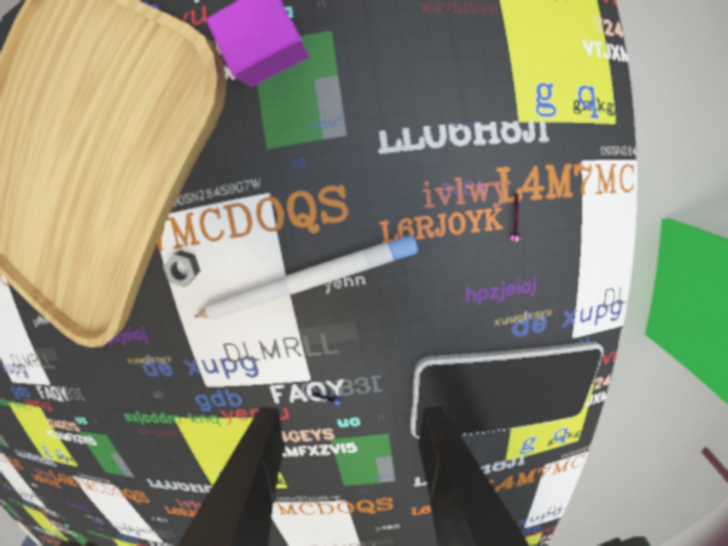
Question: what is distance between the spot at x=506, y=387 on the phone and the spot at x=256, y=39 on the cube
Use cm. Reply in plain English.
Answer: The distance from the spot at x=506, y=387 on the phone to the spot at x=256, y=39 on the cube is 25.7 cm.

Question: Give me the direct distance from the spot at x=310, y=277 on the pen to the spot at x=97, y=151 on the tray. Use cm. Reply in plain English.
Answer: Going straight from the spot at x=310, y=277 on the pen to the spot at x=97, y=151 on the tray covers 16.3 cm.

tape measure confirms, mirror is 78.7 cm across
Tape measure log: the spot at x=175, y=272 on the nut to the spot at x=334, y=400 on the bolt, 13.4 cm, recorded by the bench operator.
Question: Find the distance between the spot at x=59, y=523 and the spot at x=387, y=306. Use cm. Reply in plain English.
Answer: The vector from the spot at x=59, y=523 to the spot at x=387, y=306 has a length of 70.7 cm.

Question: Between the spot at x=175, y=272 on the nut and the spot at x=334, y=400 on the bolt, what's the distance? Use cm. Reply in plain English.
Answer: The distance from the spot at x=175, y=272 on the nut to the spot at x=334, y=400 on the bolt is 13.4 cm.

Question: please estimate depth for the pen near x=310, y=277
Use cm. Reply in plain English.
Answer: The distance between the lens and the pen near x=310, y=277 is 19.8 cm.

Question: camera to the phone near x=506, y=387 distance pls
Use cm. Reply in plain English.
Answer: In camera coordinates, the phone near x=506, y=387 has a depth of 23 cm.

